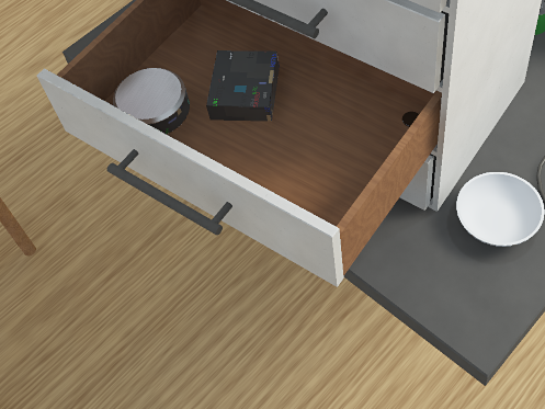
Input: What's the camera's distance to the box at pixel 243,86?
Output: approx. 0.957 m
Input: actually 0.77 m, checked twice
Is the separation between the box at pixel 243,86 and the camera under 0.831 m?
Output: yes
